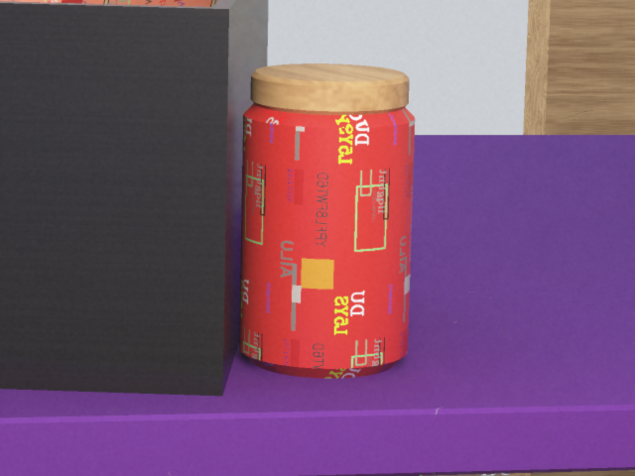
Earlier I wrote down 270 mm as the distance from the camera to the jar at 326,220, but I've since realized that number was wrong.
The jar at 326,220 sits 1065 mm from the camera.
